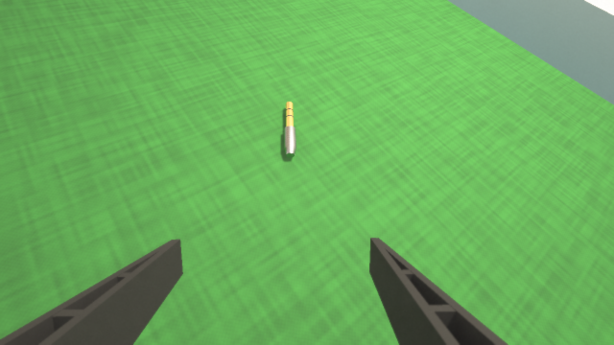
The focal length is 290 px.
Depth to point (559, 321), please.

About 0.18 m.

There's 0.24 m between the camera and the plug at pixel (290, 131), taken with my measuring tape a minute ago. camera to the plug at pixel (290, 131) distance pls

0.24 m.

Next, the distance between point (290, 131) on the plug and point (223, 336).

About 0.15 m.

